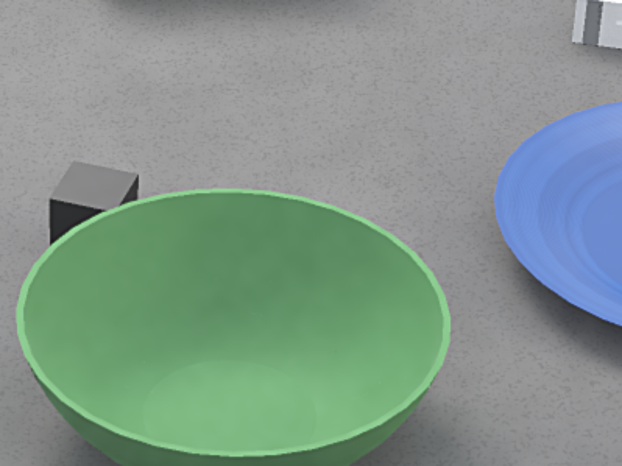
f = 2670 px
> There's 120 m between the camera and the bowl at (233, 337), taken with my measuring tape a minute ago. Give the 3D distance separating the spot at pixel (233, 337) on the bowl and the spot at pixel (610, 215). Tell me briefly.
approx 21 centimetres
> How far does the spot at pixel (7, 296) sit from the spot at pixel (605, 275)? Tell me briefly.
They're about 28 centimetres apart.
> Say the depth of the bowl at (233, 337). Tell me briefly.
It looks closer to 121 centimetres, so I'd double-check that 120 m.
